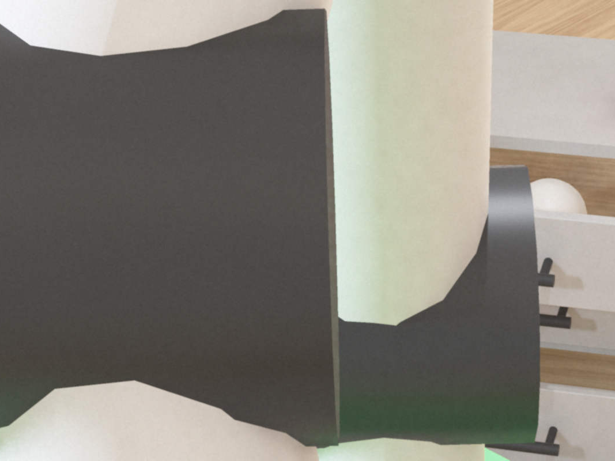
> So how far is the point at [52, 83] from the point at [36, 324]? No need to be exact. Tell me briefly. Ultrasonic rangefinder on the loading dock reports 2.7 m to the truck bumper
About 0.04 m.
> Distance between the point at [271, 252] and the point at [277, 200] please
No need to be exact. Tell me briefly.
roughly 0.01 m
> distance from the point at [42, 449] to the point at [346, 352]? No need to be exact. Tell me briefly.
Just about 0.23 m.
